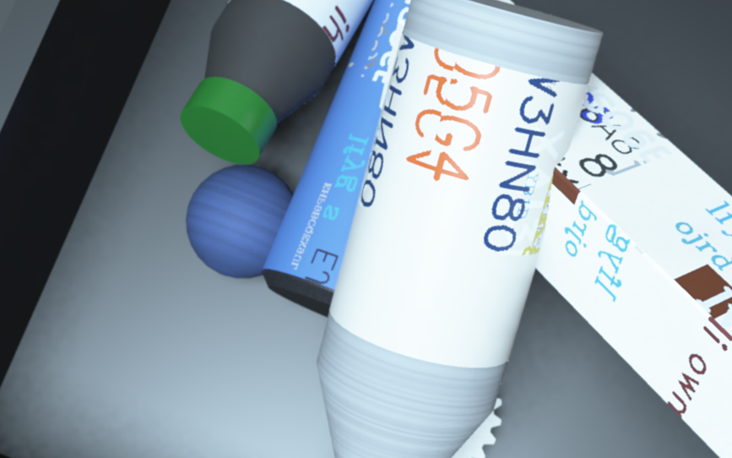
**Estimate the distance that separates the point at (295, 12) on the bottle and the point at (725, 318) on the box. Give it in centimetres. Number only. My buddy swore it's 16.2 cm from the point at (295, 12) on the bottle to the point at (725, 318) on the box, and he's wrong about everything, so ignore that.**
18.9

